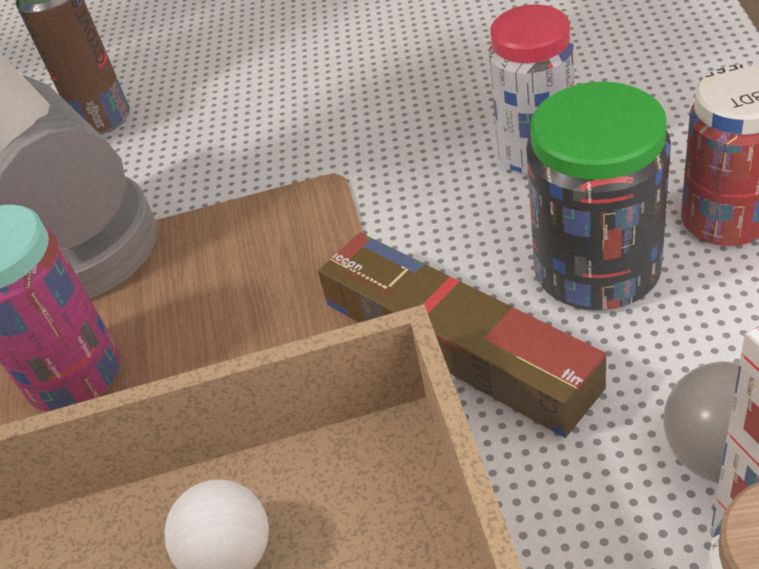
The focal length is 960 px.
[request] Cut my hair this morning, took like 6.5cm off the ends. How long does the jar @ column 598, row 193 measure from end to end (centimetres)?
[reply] 14.6
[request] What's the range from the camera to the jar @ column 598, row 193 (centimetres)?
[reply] 55.8
